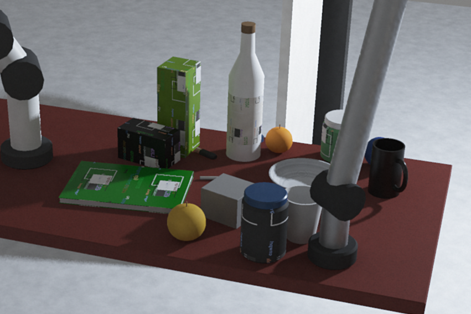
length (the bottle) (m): 0.31
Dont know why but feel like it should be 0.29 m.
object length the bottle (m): 0.31
